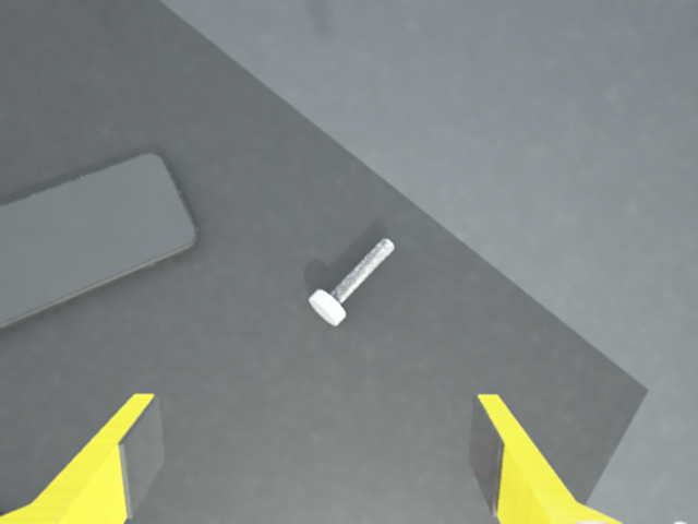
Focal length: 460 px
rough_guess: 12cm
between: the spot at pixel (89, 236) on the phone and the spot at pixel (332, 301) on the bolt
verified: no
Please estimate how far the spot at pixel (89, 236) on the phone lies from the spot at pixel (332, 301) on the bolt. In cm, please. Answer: Around 16.1cm.
